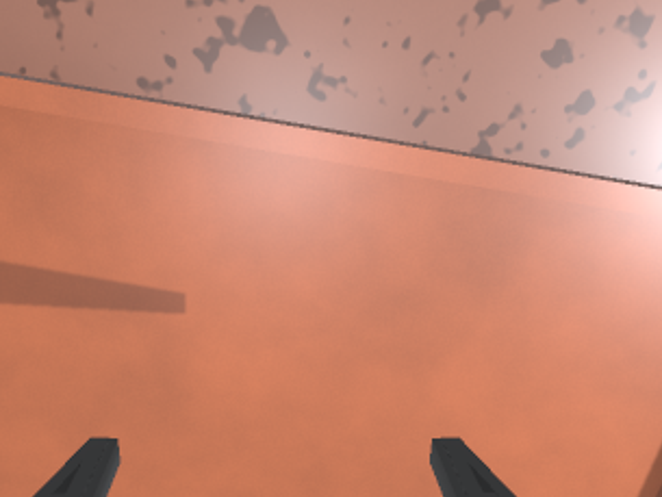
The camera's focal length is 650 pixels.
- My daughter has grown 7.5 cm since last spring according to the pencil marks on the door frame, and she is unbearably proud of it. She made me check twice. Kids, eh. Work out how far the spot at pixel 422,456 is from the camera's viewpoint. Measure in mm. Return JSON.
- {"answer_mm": 240}
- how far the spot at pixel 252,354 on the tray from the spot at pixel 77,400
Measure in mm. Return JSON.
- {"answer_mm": 67}
